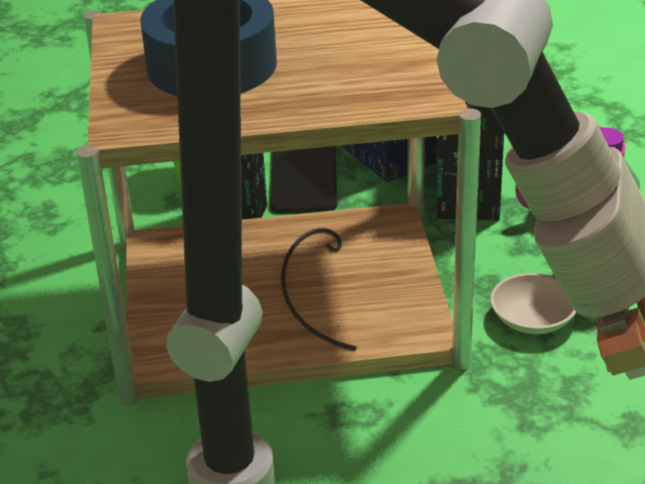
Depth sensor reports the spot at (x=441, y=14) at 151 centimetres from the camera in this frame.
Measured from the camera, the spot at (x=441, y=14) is 151 centimetres away.
